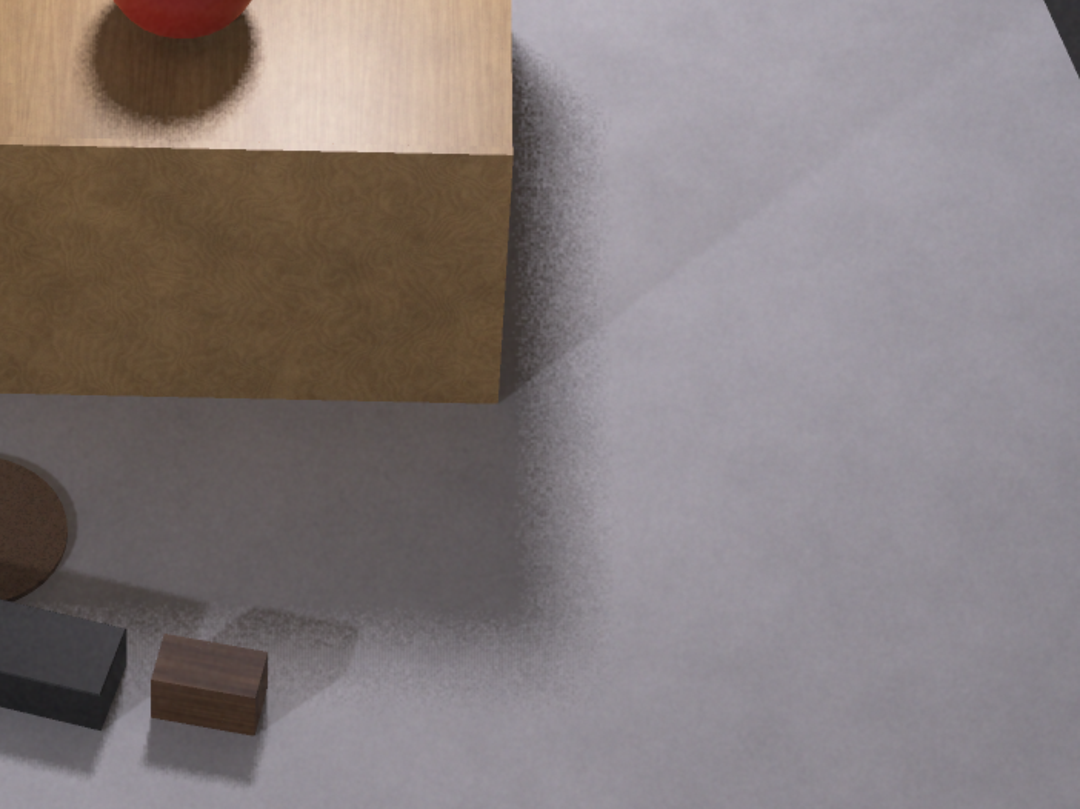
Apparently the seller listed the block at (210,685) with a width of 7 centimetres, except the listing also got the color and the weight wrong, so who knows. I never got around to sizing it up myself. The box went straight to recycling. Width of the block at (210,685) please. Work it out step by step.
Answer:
Depth ~ 326.3 cm
Edge pixels: (153, 674), (265, 694)
Size in the image = sqrt((265 - 153)**2 + (694 - 674)**2) = 114 px
Focal length ~ 6320 px
Physical size = depth * size in the image / focal length = 326.3 * 114 / 6320 = 5.9 cm
